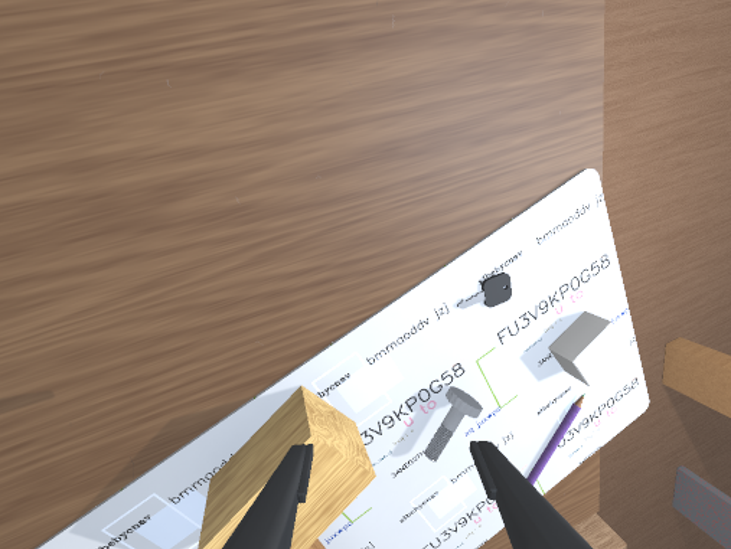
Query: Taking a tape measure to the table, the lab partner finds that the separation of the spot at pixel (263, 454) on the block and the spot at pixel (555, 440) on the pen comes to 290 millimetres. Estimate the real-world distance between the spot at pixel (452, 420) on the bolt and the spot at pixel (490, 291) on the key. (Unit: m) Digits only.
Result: 0.107
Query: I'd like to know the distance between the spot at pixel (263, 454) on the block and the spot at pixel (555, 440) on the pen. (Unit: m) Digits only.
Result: 0.29
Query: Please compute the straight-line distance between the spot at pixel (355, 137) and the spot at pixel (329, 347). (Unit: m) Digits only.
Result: 0.141
